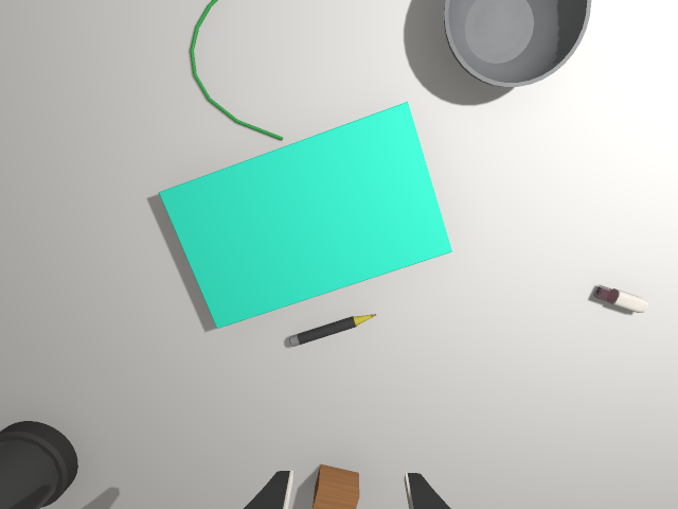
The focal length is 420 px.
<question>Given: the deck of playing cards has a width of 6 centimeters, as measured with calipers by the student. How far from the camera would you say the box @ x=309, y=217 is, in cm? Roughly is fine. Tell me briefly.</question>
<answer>Estimated at 36 centimeters.</answer>
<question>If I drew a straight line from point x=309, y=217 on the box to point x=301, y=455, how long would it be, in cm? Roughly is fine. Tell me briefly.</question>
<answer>roughly 25 centimeters</answer>
